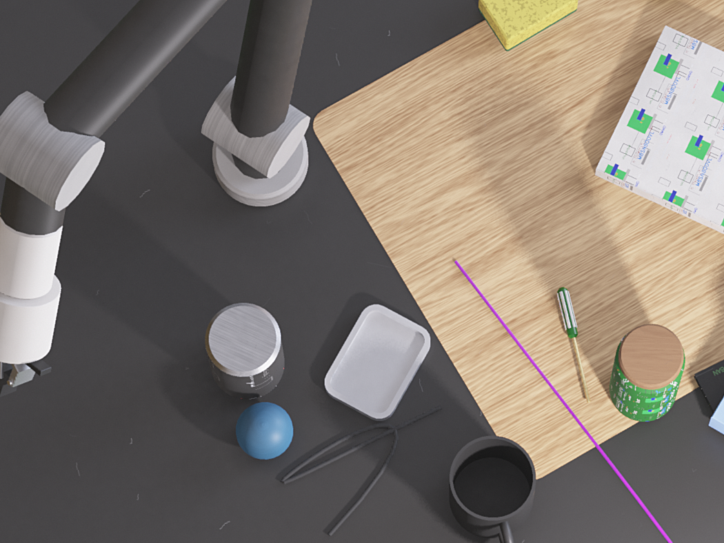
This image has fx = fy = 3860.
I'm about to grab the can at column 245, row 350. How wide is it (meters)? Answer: My estimate is 0.07m.
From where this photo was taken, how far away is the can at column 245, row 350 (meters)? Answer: The camera is 3.76m from the can at column 245, row 350.
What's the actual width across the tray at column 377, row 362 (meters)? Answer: Somewhere near 0.08m.
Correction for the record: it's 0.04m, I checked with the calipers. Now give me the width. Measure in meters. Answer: 0.04m wide.
